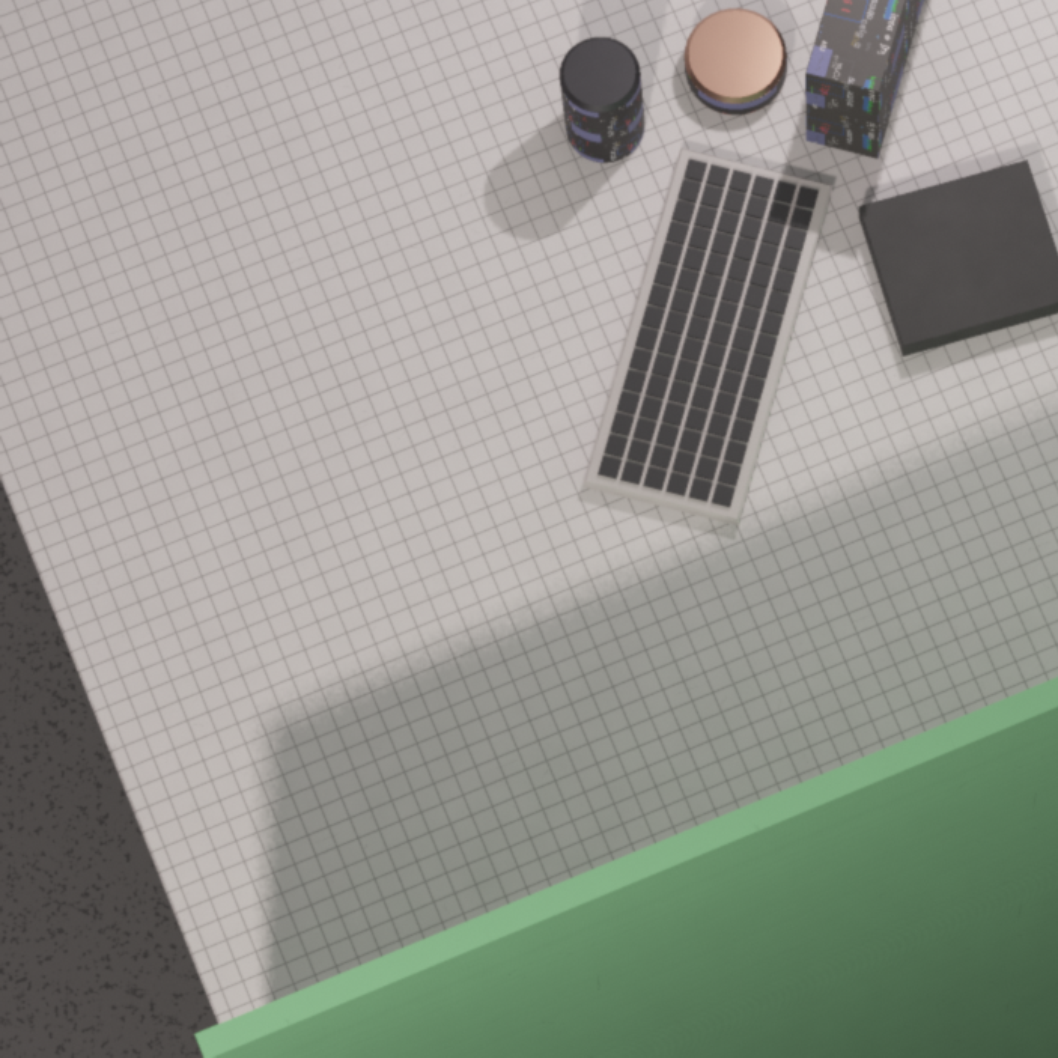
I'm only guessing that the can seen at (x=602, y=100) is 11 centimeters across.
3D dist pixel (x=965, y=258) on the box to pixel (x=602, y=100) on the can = 33 centimeters
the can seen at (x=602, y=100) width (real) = 6 centimeters
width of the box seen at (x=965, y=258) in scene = 15 centimeters
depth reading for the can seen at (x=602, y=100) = 458 centimeters
